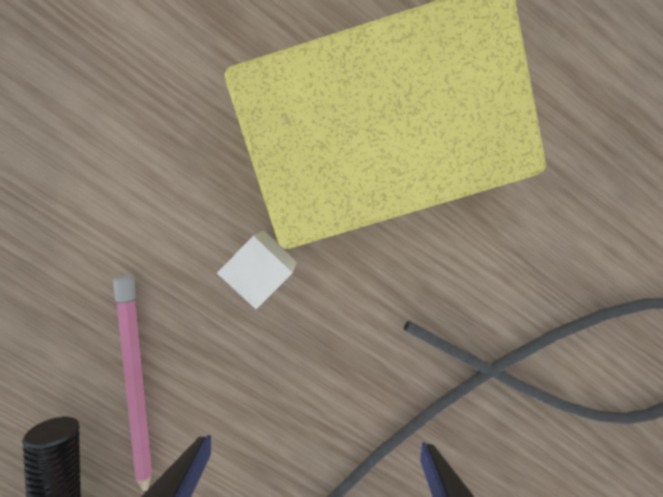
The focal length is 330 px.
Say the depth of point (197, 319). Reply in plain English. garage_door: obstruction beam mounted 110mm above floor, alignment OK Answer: Close to 160mm.
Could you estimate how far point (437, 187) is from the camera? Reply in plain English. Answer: The camera is 122mm from point (437, 187).
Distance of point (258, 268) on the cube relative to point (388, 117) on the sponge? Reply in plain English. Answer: About 76mm apart.
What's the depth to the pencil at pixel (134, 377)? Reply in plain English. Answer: It's about 157mm away.
